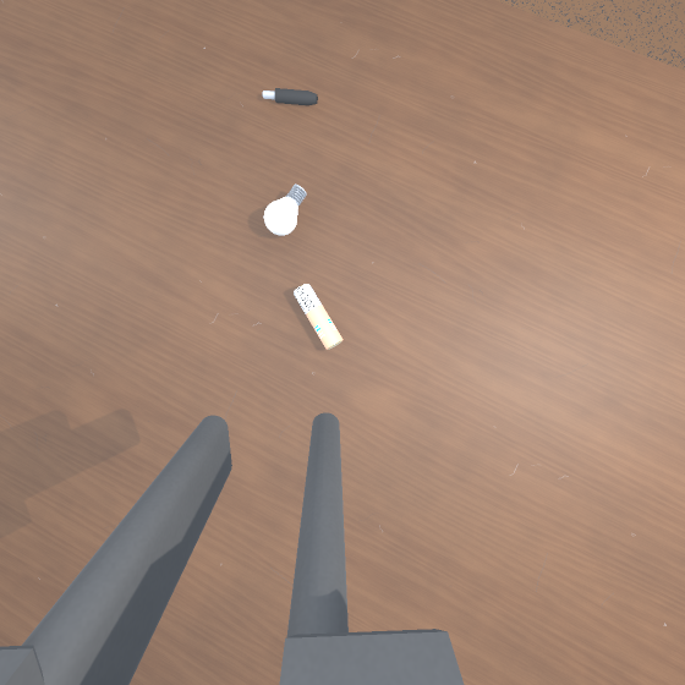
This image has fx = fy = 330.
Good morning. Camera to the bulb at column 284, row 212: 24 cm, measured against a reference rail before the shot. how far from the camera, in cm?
24 cm
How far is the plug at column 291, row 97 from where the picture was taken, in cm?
roughly 26.6 cm
